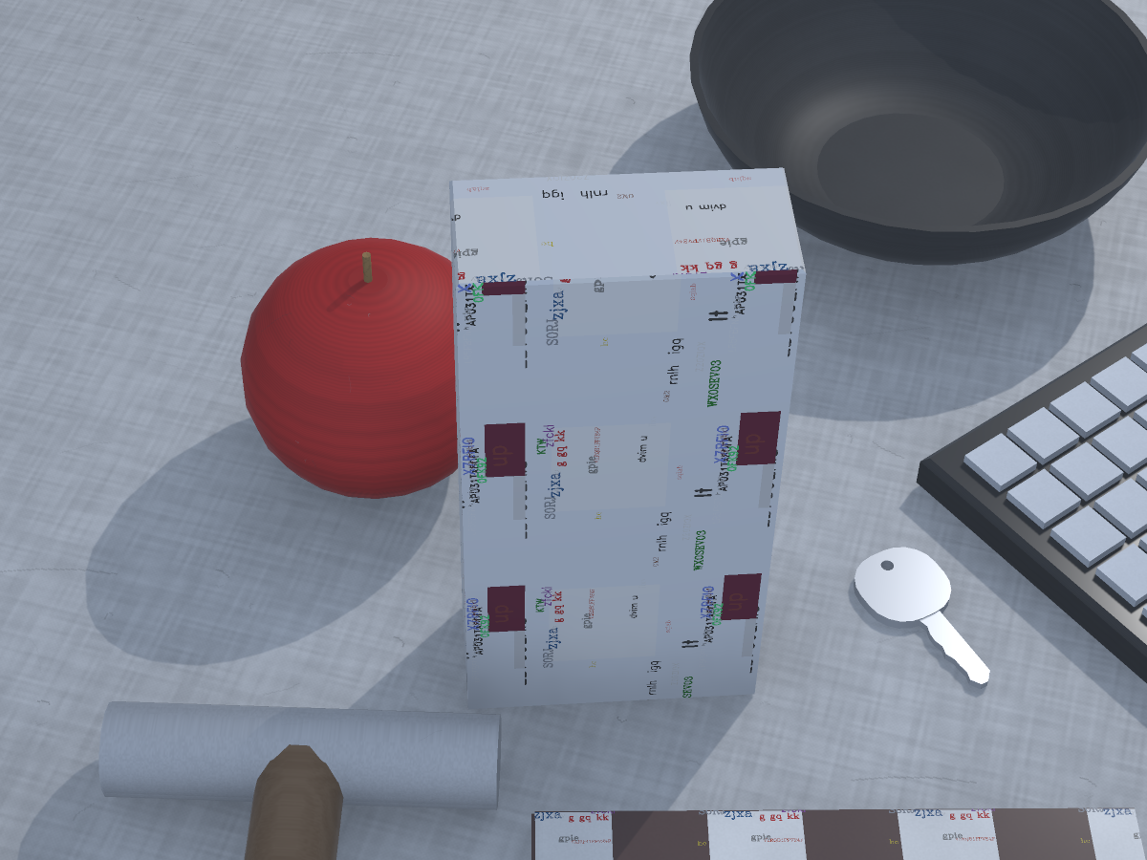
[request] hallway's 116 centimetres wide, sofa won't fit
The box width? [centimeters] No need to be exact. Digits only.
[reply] 9
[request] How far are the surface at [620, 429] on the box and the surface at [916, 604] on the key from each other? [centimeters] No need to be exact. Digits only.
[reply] 15
